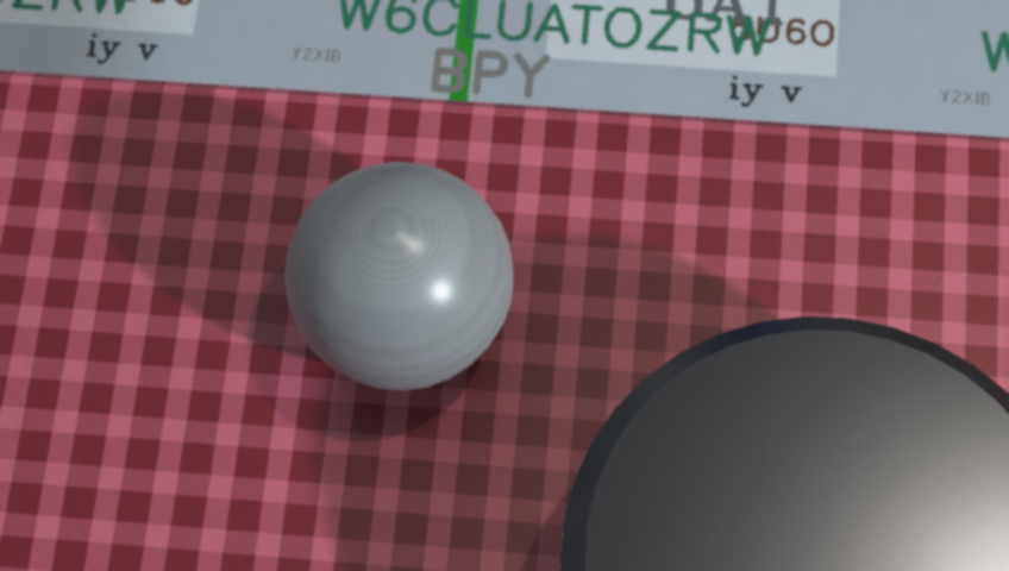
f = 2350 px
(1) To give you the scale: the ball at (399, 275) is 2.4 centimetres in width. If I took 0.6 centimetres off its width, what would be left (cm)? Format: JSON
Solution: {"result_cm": 1.8}
